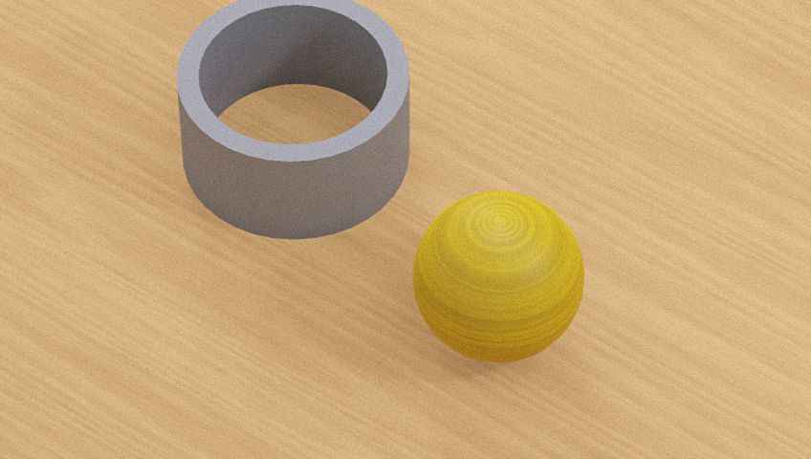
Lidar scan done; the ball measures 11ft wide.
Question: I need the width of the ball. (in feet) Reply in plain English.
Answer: It looks closer to 0.2ft, so I'd double-check that 11ft.

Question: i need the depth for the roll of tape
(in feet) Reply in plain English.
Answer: Estimated at 4.5ft.

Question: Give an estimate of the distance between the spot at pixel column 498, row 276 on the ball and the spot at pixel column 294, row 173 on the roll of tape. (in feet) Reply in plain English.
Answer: Approximately 0.3ft.

